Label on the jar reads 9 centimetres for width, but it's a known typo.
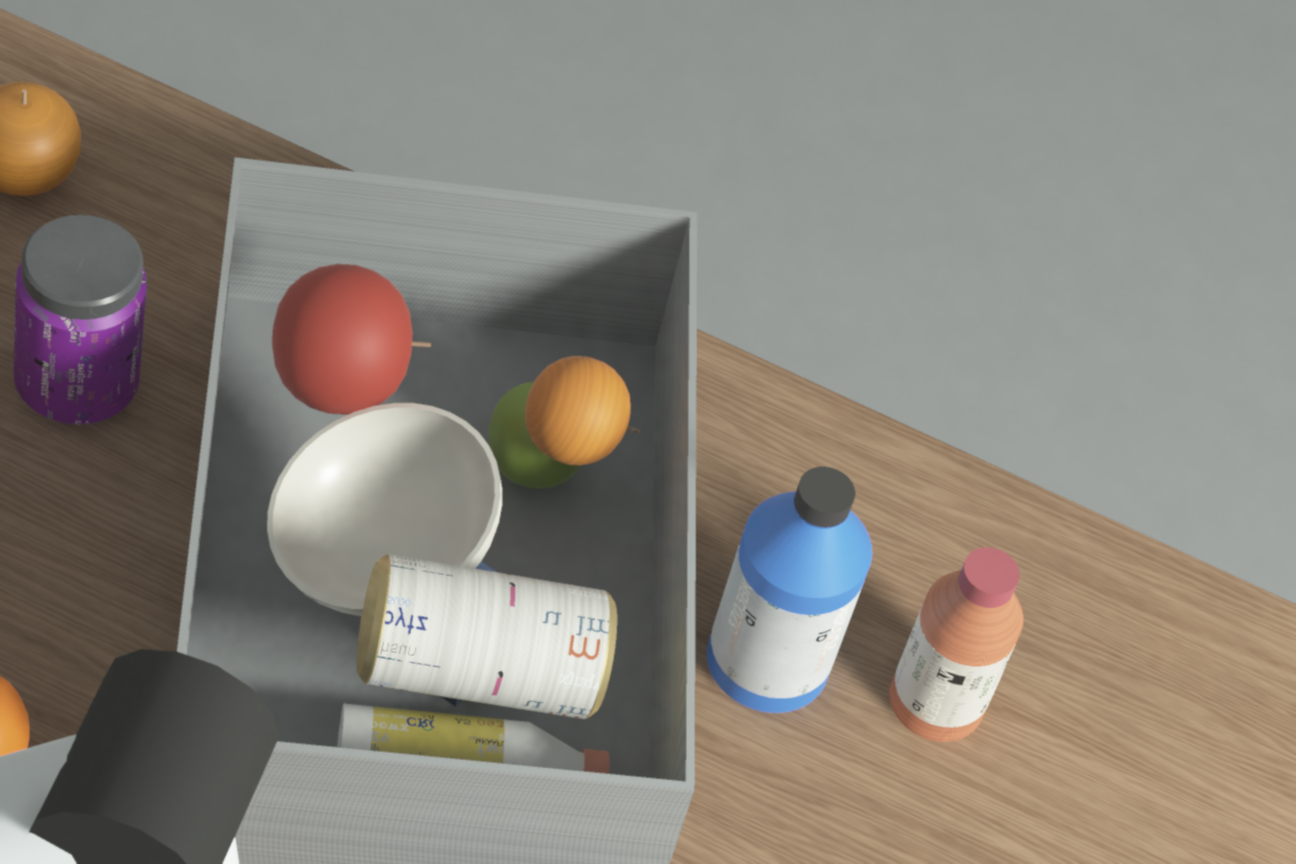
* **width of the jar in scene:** 7 centimetres
